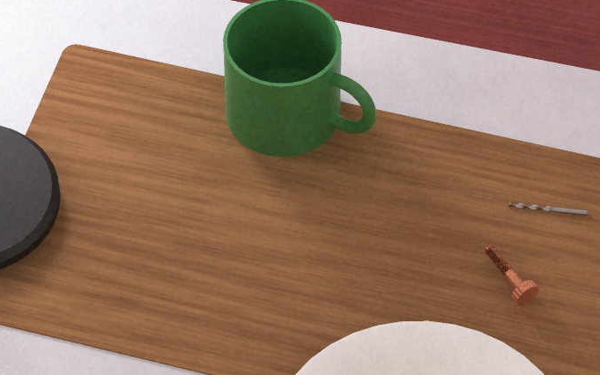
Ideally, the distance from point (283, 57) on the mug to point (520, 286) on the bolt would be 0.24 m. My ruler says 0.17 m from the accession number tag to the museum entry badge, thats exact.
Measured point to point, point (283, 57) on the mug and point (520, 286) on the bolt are 0.27 m apart.
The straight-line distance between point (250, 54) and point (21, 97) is 0.18 m.
